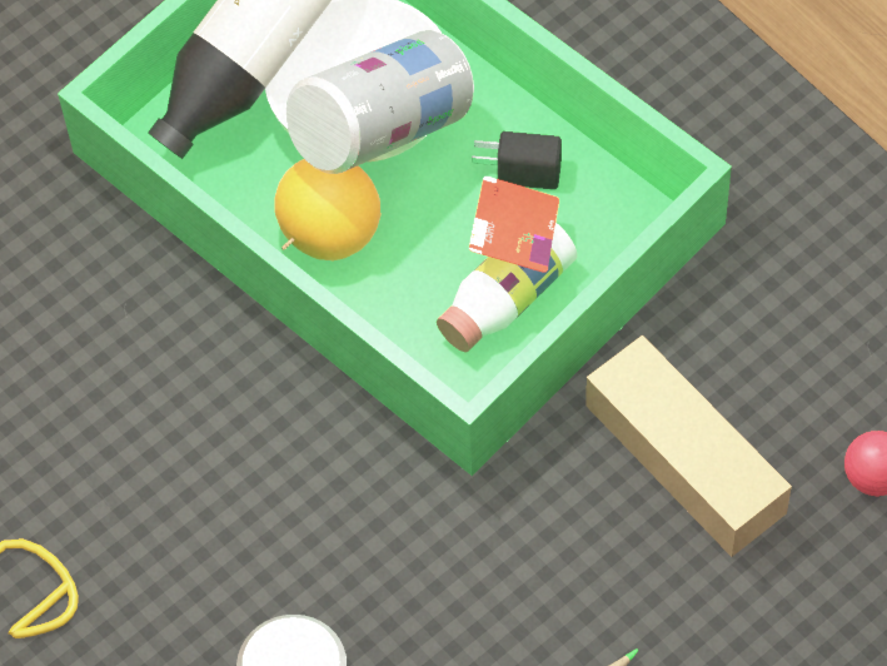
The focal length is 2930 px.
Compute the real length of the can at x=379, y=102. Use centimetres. About 13 cm.
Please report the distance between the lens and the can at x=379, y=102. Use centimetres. About 191 cm.
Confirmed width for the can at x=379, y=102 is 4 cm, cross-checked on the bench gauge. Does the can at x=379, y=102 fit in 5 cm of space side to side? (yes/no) Yes.
